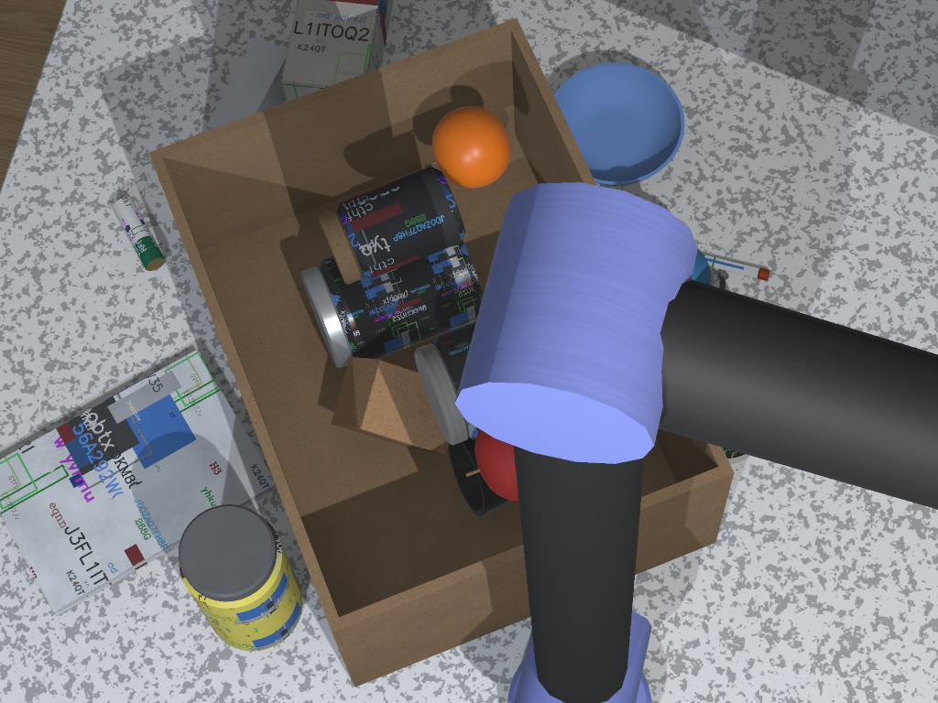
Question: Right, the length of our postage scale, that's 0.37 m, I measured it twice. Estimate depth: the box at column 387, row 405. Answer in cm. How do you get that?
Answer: Actual span: about 7.8 cm
Endpoints: (340, 387), (433, 415)
Apparent span = sqrt((433 - 340)^2 + (415 - 387)^2) = 97 px
Focal length: about 1990 px
Depth = focal length * actual span / apparent span = 1990 * 7.8 / 97 = 160.0 cm
